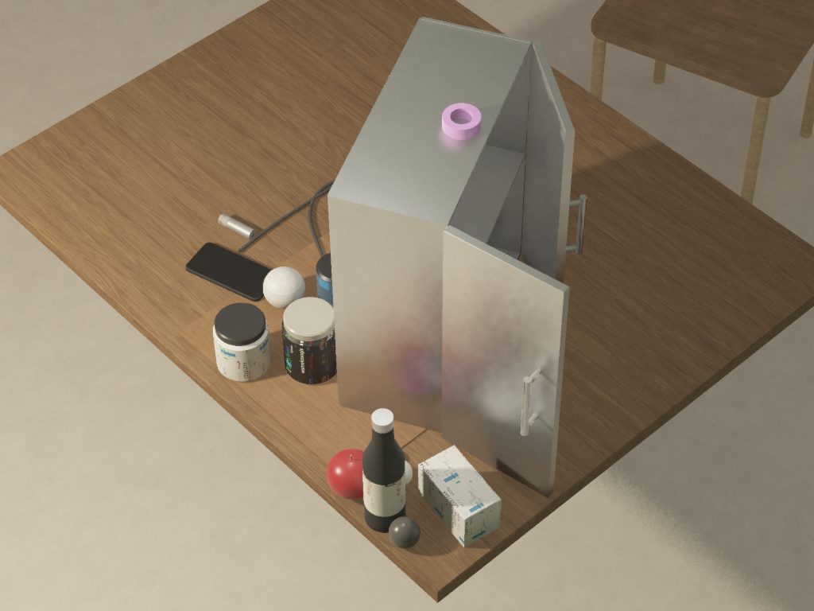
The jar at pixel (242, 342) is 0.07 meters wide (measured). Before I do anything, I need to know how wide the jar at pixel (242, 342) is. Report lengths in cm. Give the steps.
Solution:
Actual size: about 7.0 cm (your figure)
There's nothing to calculate: the width is 7.0 cm.
